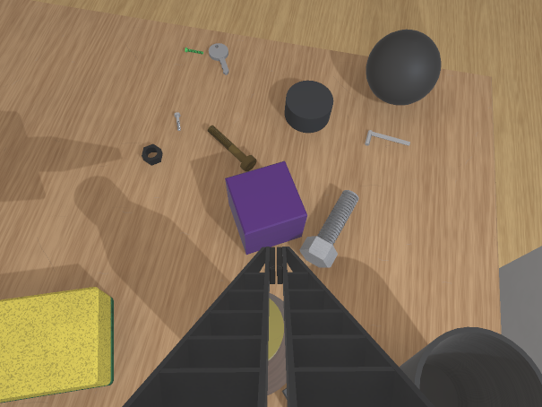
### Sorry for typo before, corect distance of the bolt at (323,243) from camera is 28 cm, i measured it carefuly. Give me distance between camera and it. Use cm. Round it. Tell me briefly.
28 cm.

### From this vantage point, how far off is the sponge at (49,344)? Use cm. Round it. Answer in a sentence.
The camera is 24 cm from the sponge at (49,344).

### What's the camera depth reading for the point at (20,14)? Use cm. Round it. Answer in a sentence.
The camera is 38 cm from the point at (20,14).

